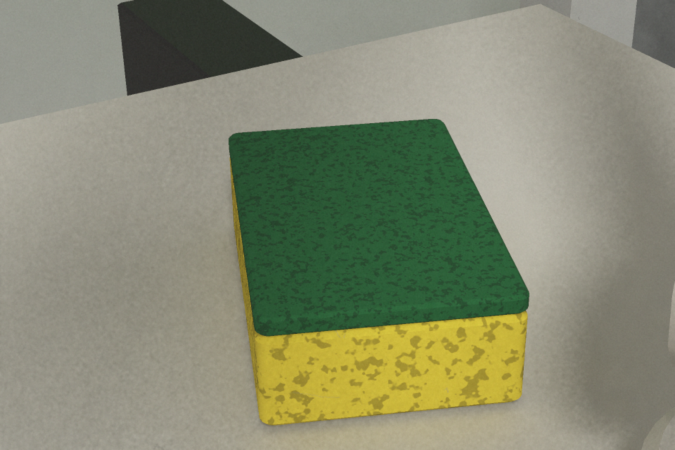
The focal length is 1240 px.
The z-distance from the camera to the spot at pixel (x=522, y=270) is 40.8 cm.
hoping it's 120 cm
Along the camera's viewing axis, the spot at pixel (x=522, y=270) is 40.8 cm out.
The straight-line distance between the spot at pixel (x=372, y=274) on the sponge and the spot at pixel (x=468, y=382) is 4 cm.
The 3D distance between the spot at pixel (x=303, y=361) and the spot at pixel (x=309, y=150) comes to 9.8 cm.
